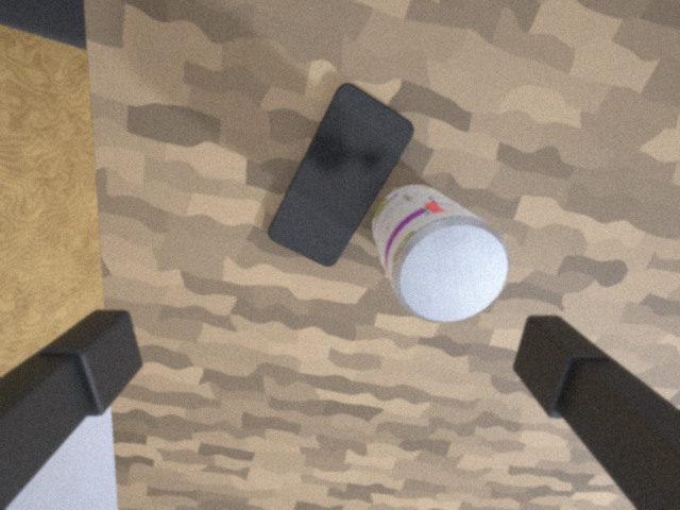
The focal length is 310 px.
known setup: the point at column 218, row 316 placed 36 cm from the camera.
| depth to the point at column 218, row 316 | 36 cm |
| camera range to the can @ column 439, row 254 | 20.4 cm |
